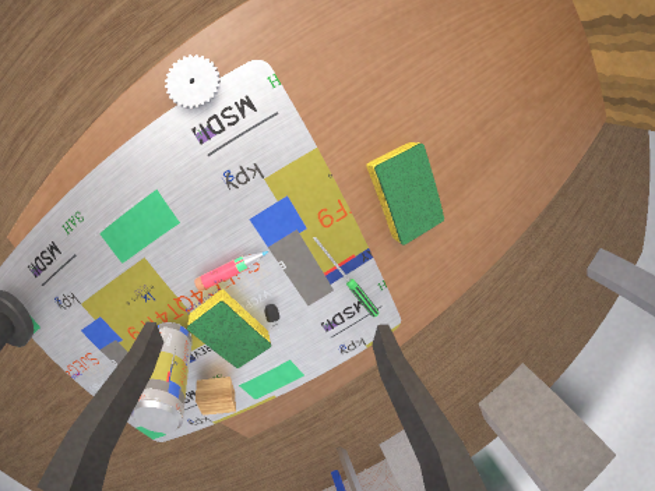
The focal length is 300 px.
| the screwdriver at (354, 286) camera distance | 0.365 m. |
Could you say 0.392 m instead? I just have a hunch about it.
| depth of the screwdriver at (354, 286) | 0.365 m. |
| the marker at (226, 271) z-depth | 0.305 m. |
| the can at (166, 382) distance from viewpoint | 0.235 m. |
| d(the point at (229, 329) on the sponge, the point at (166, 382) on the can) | 0.097 m. |
